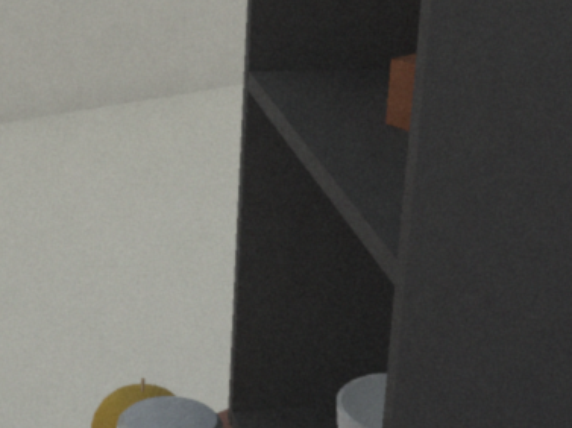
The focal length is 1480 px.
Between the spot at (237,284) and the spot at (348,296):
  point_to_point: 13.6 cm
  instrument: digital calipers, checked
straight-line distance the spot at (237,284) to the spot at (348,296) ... 13.6 cm
